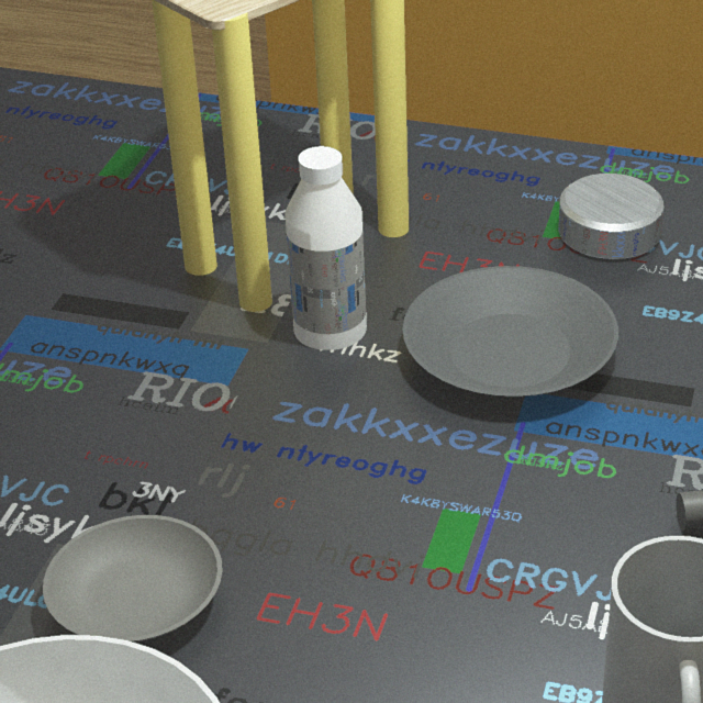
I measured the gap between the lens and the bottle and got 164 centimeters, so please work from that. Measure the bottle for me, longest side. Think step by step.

Distance from the camera = 164.0 cm (given)
Endpoints: (318, 147), (332, 350)
Apparent size = sqrt((332 - 318)**2 + (350 - 147)**2) = 203 px
Focal length ~ 1640 px
Real size = distance from the camera * apparent size / focal length = 164.0 * 203 / 1640 = 20.3 cm
